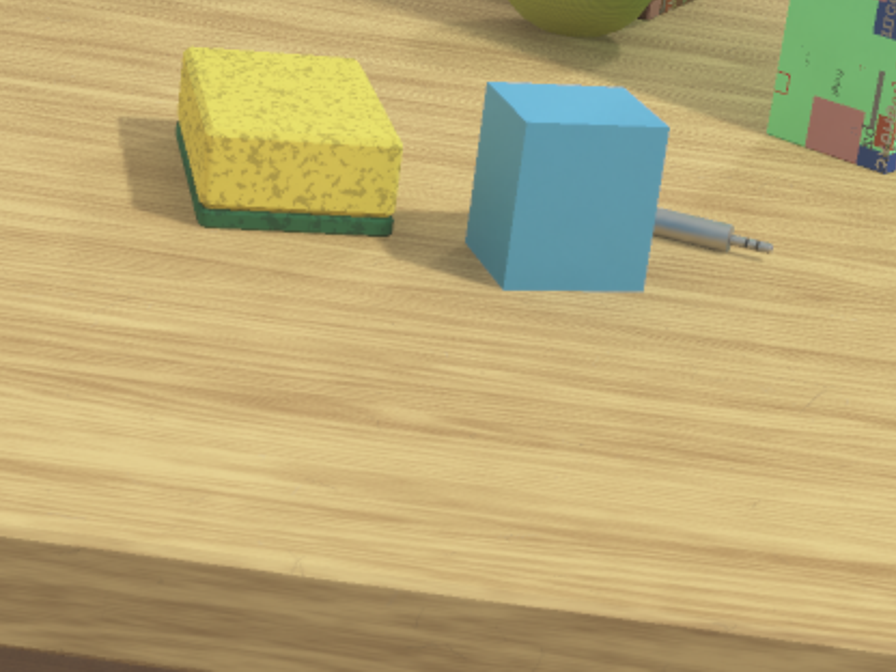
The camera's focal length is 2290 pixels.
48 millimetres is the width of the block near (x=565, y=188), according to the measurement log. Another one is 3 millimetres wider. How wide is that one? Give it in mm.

Going by the figure you gave, it's 51 millimetres.

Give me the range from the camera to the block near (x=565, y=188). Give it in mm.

In camera coordinates, the block near (x=565, y=188) has a depth of 561 millimetres.

